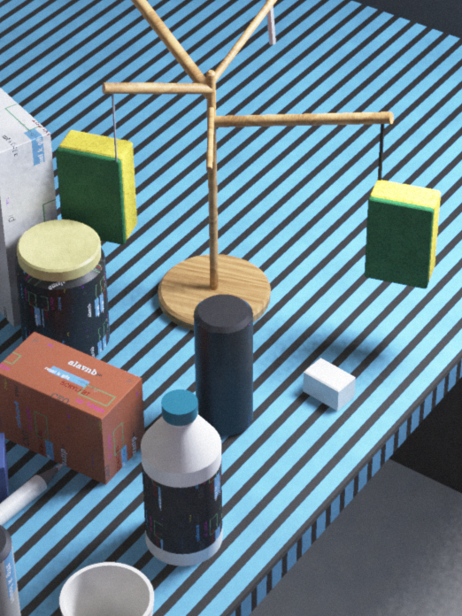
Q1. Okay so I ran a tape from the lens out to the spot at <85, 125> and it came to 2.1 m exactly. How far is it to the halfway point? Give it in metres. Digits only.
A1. 1.05

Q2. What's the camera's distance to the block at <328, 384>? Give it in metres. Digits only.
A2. 1.73

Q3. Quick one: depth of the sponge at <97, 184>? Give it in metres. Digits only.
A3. 1.75

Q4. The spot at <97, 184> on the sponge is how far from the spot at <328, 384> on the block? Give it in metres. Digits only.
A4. 0.29

